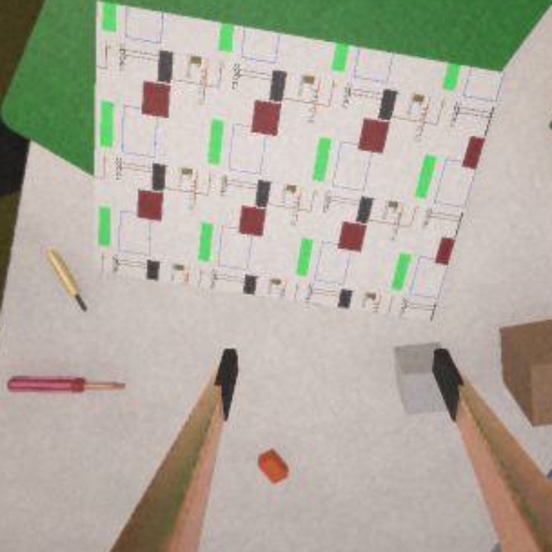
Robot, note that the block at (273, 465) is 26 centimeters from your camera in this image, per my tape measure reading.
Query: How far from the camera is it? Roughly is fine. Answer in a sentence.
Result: That's given as 26 centimeters.
